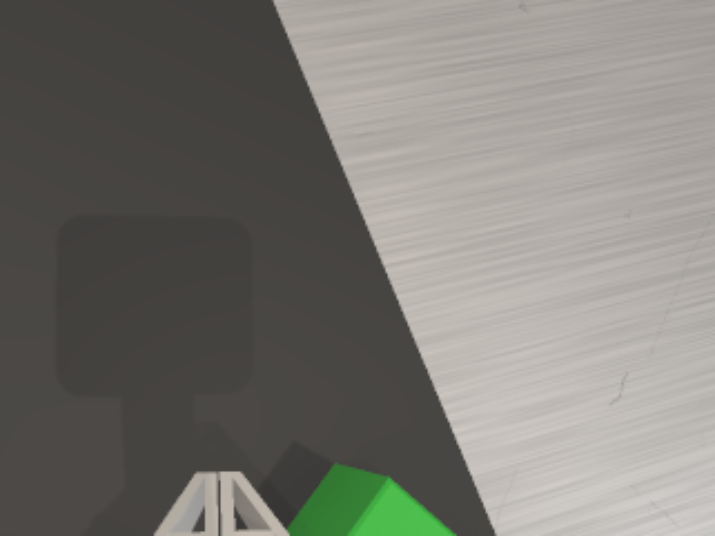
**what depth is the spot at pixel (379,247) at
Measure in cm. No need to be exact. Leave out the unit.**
25

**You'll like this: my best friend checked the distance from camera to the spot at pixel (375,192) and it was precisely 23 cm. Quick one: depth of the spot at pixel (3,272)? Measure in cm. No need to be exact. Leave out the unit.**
19

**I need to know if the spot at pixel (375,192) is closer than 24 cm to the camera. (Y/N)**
Y

